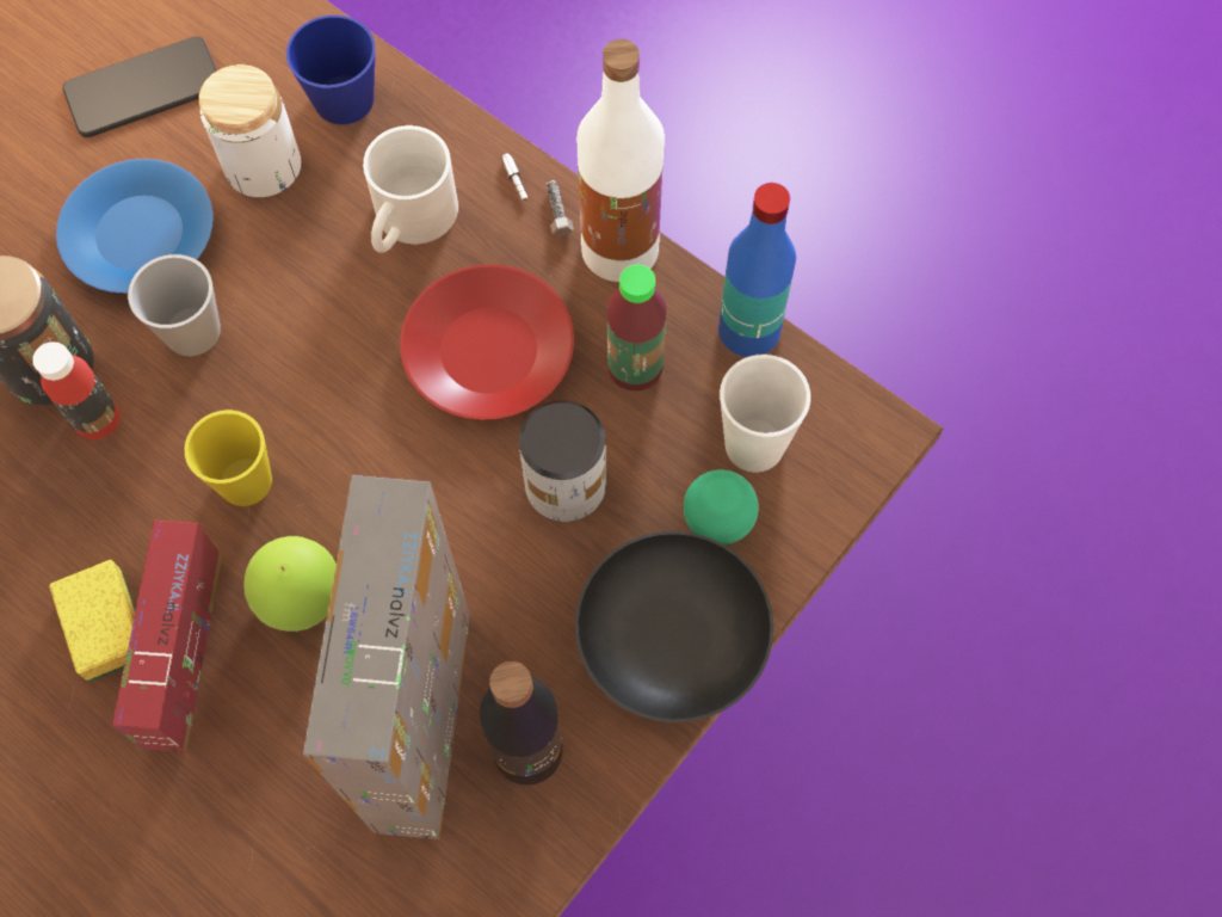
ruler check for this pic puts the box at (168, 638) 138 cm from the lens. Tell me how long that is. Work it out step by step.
Depth ~ 138.0 cm (as stated)
Edge pixels: (147, 747), (189, 523)
Apparent size = sqrt((189 - 147)**2 + (747 - 523)**2) = 228 px
Focal length ~ 1520 px
Physical size = depth * apparent size / focal length = 138.0 * 228 / 1520 = 20.7 cm
